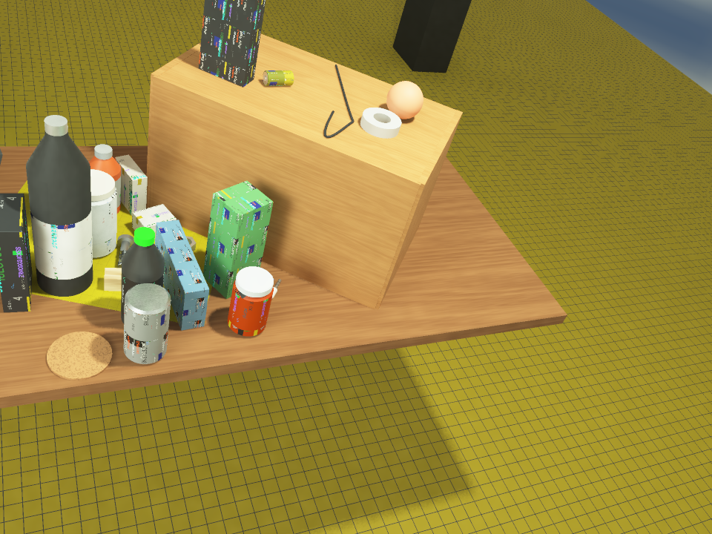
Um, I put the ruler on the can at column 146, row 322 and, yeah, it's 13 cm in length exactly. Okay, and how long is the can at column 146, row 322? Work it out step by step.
Physical span = 13.0 cm (your figure)
Answer: 13.0 cm
